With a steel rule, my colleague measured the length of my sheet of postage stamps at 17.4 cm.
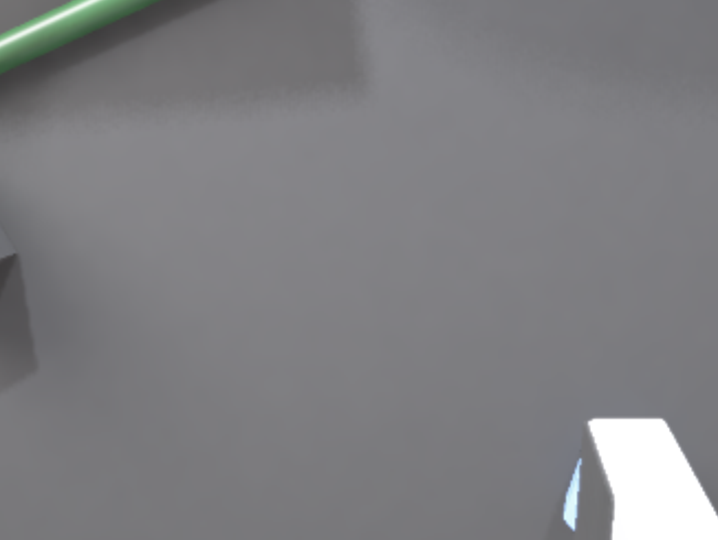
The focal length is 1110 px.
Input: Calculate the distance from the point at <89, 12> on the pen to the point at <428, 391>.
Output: 10.1 cm
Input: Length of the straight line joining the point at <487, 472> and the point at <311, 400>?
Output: 3.9 cm
